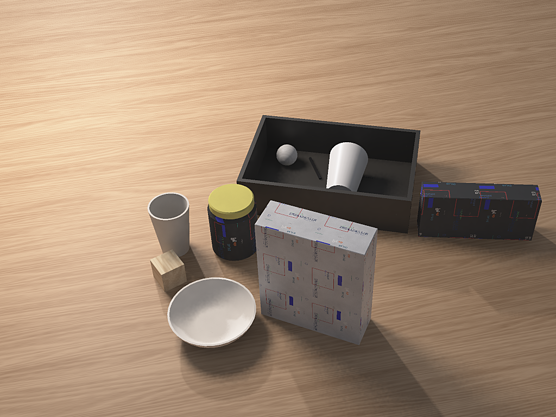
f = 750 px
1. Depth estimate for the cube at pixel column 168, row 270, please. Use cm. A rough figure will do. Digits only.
119
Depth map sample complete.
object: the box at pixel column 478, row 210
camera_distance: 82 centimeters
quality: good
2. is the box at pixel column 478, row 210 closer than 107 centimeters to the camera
Yep.
